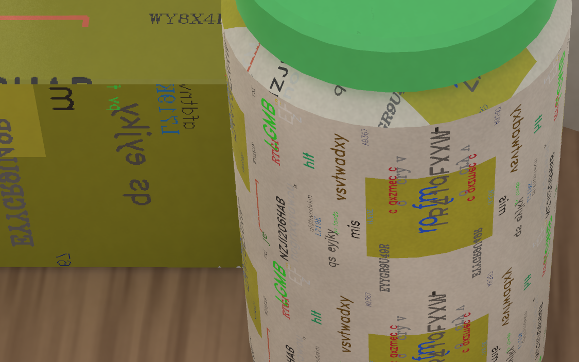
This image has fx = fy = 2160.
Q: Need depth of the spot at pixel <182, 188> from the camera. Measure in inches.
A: 21
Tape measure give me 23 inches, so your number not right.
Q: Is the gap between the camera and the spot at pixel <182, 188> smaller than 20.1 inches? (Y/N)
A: N
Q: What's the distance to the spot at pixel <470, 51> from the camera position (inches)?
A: 18.1
